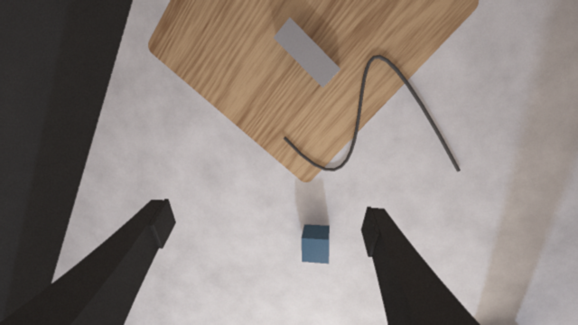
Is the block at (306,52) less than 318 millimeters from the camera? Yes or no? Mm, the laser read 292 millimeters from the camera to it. Yes.
